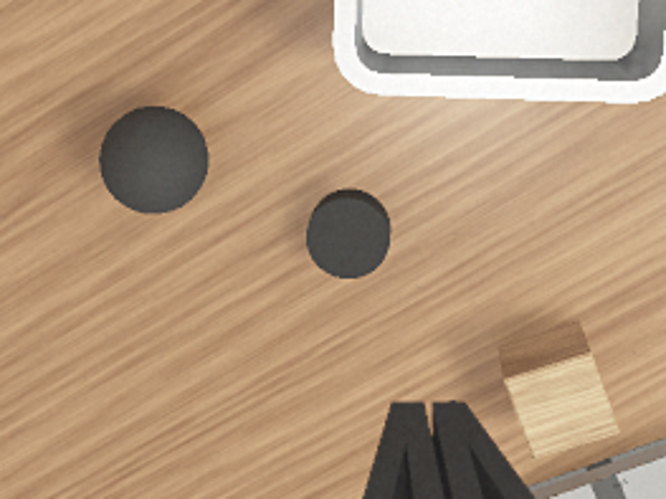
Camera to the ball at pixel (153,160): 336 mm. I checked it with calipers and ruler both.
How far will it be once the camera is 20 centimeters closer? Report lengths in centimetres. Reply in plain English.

That would be 13.6 centimeters.

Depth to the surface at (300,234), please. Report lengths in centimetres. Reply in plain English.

Depth: 37.4 centimeters.

